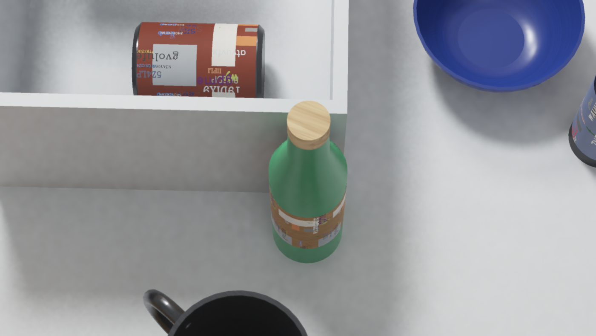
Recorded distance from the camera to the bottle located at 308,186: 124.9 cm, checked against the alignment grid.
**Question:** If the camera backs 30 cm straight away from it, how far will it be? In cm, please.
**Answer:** 154.9 cm

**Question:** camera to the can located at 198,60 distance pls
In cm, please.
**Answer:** 143 cm

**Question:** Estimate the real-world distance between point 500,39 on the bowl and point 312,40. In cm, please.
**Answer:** 23.2 cm

